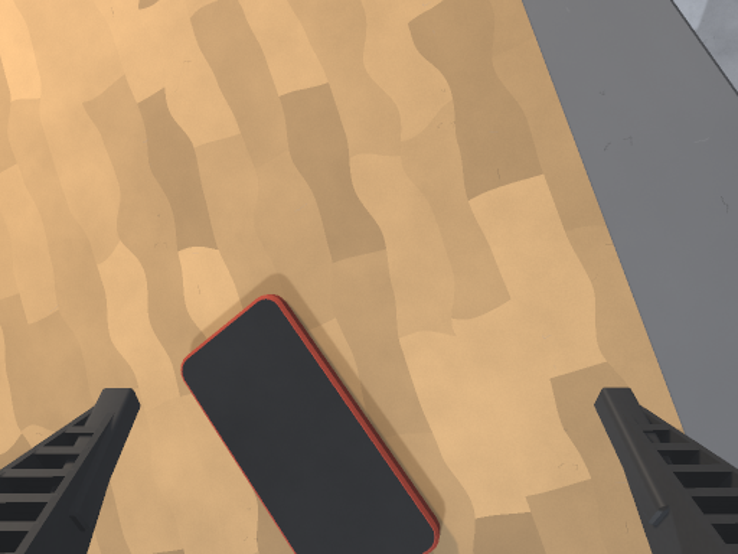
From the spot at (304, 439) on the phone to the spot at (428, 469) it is 6 cm.
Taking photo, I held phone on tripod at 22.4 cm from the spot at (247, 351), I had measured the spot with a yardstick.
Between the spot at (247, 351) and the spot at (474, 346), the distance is 10.4 cm.
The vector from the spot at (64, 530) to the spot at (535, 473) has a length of 17.6 cm.
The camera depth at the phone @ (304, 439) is 21.7 cm.
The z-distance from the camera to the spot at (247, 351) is 22.4 cm.
